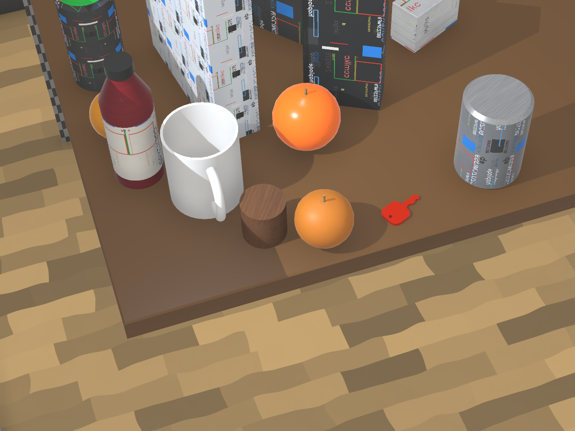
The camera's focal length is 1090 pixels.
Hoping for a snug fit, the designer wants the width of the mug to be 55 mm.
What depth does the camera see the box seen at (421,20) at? 1300 mm
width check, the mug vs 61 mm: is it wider yes
